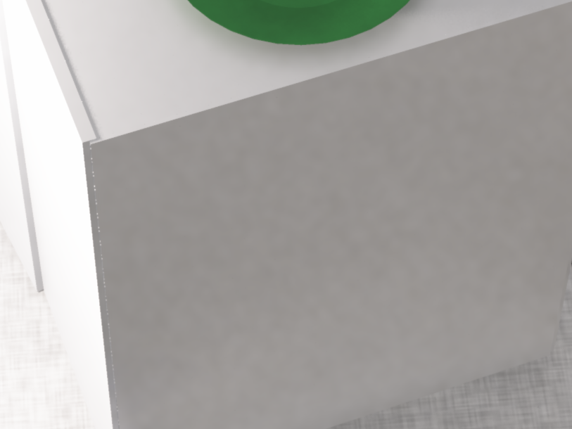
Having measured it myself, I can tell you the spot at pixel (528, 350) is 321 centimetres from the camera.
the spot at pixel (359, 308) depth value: 295 centimetres
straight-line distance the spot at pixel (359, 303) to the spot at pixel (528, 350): 36 centimetres
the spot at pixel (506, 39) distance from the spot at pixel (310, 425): 76 centimetres
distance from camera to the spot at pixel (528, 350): 321 centimetres
